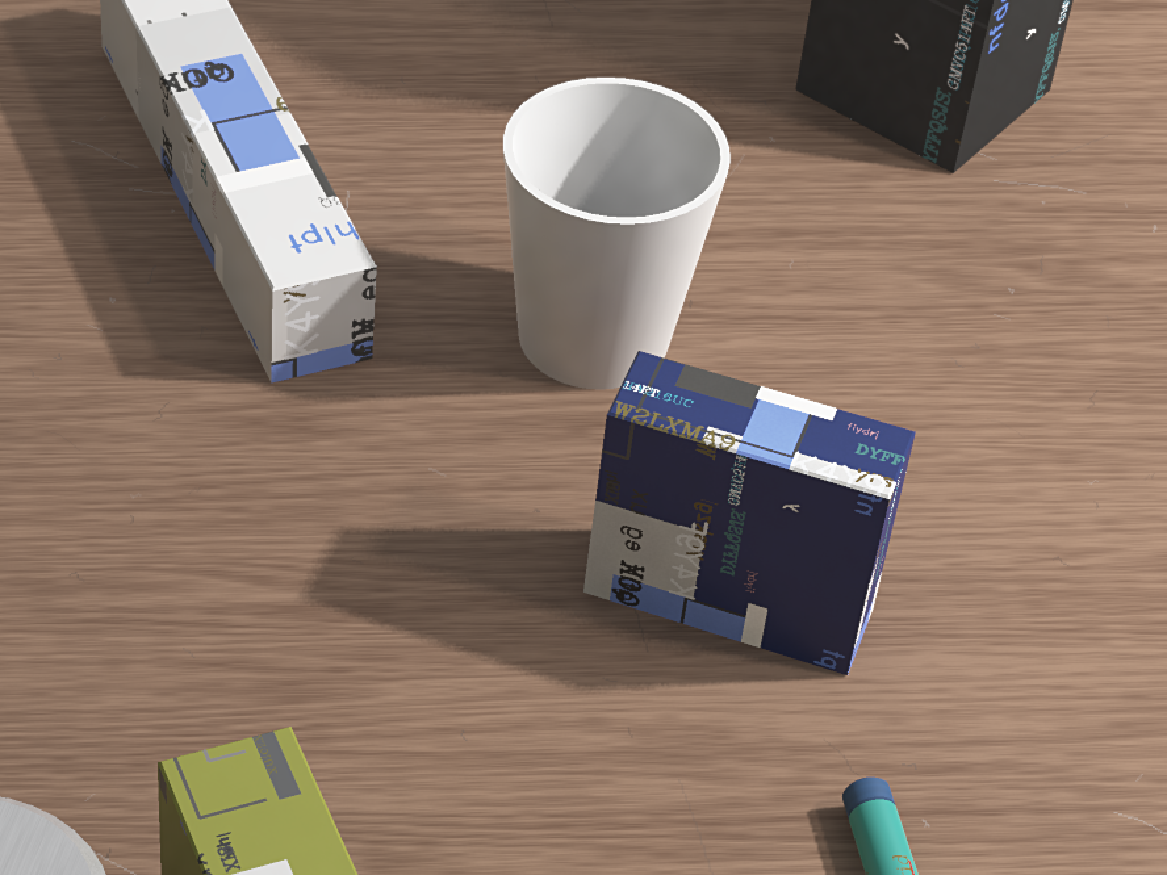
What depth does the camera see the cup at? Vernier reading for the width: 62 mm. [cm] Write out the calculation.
True size ≈ 6.2 cm (from the question)
Edge pixels: (508, 200), (695, 262)
Size in the image = √((695 - 508)² + (262 - 200)²) = 197 px
Focal length ≈ 2920 px
Depth = focal length × true size / size in the image = 2920 × 6.2 / 197 = 91.9 cm
